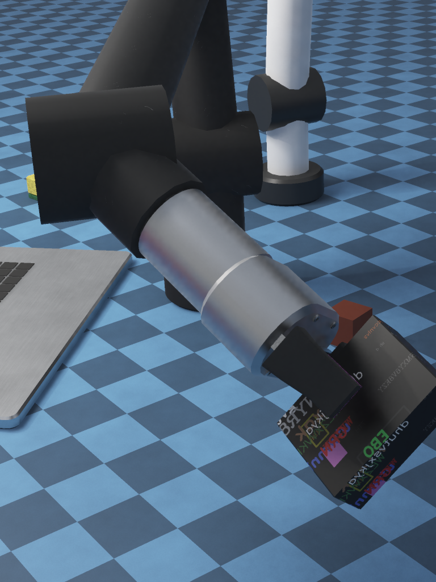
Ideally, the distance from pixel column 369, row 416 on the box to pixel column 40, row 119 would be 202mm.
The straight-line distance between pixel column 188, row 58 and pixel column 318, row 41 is 1231mm.
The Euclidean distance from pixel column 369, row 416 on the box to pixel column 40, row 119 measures 273mm.
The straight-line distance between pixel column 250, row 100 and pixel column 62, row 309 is 411mm.
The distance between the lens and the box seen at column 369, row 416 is 593mm.
